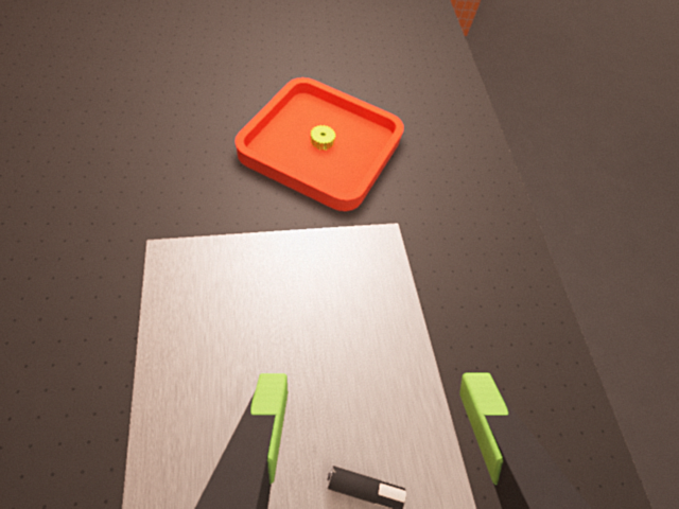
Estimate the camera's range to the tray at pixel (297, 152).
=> 16.5 in.
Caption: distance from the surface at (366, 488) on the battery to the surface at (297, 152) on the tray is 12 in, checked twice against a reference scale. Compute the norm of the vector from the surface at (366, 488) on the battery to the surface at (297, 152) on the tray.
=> 12 in.
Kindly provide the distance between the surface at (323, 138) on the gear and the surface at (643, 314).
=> 43.8 in.
